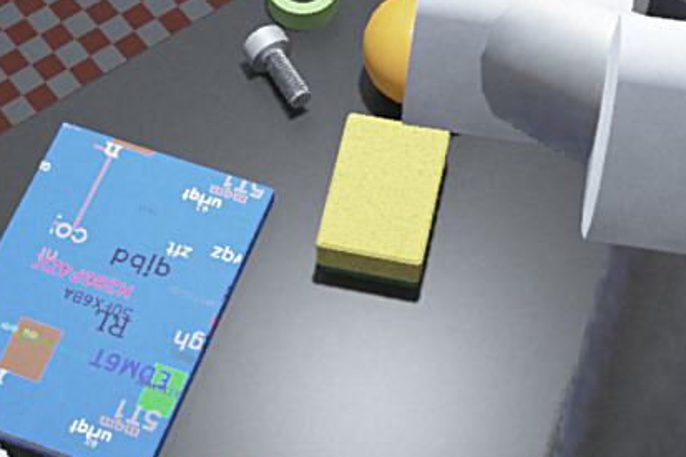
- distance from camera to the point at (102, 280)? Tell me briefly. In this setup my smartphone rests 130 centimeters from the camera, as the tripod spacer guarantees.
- The camera depth at the point at (102, 280) is 108.3 centimeters.
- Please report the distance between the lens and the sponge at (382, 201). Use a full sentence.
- The sponge at (382, 201) has a depth from the camera of 109.6 centimeters.
